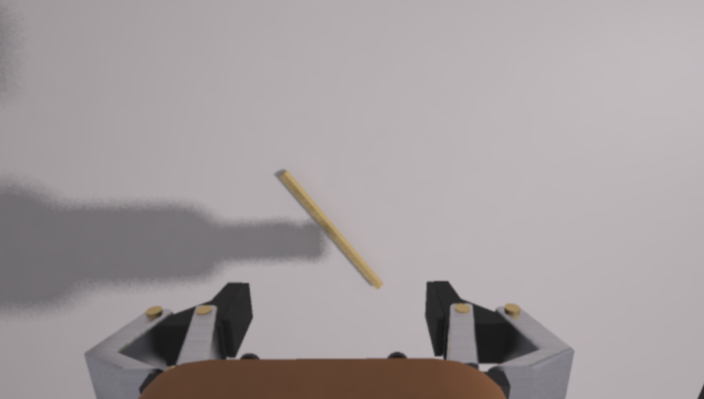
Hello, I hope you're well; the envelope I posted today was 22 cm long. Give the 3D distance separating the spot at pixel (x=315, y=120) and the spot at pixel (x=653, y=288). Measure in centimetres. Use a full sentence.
As the crow flies, the spot at pixel (x=315, y=120) to the spot at pixel (x=653, y=288) is 19.2 cm.
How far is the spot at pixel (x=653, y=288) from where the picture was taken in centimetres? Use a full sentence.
Along the camera's viewing axis, the spot at pixel (x=653, y=288) is 20.9 cm out.
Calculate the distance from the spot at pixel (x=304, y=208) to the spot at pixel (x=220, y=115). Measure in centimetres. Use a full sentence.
Measured point to point, the spot at pixel (x=304, y=208) and the spot at pixel (x=220, y=115) are 5.7 cm apart.
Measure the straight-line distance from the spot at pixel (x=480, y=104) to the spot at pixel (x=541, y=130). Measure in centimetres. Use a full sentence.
A string stretched from the spot at pixel (x=480, y=104) to the spot at pixel (x=541, y=130) would measure 3.1 cm.
